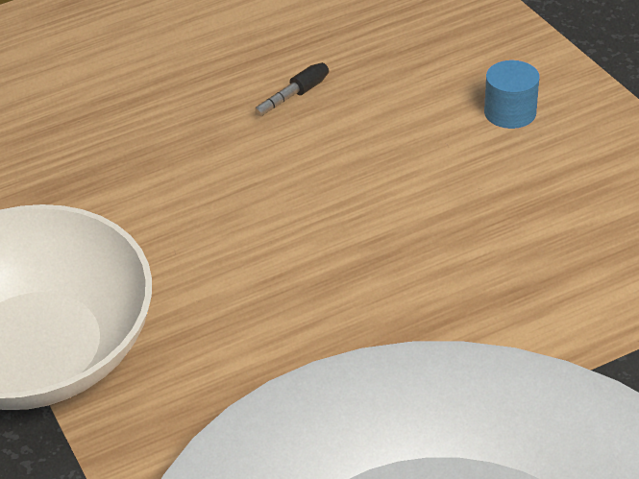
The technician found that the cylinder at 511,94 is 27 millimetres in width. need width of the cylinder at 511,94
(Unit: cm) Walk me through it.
True size = 2.7 cm (as stated)
So the width is 2.7 cm.
